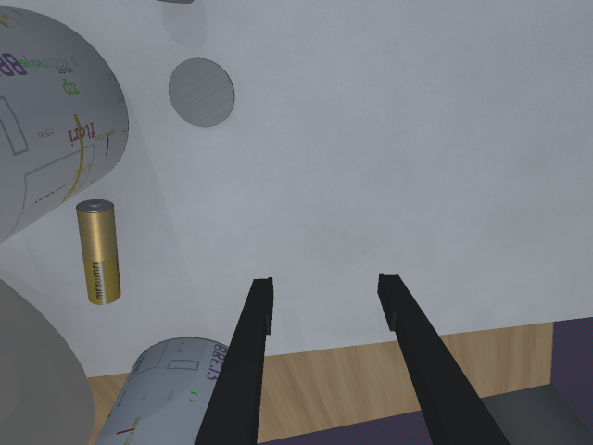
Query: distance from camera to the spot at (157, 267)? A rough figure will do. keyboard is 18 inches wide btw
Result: 7 inches
